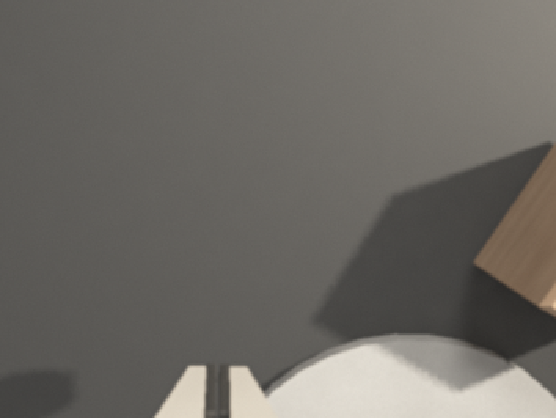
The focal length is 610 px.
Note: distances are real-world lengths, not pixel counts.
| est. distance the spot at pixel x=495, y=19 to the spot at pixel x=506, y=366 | 0.085 m |
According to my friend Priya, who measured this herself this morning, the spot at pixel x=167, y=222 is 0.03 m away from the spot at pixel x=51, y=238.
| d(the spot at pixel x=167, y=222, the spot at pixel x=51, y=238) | 0.03 m |
